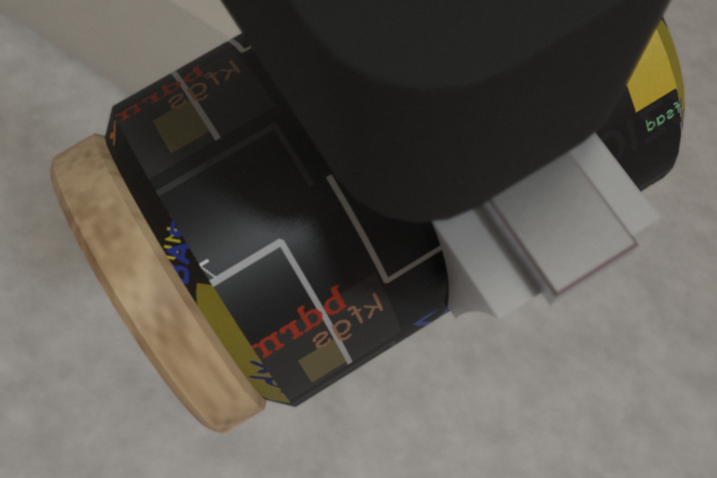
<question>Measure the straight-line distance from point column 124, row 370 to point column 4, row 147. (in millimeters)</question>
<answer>520 mm</answer>
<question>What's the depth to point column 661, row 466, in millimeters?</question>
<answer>1524 mm</answer>
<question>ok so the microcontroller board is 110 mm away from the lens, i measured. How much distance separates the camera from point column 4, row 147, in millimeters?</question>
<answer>1650 mm</answer>
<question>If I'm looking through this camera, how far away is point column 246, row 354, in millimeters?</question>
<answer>197 mm</answer>
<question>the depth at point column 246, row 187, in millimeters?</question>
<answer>189 mm</answer>
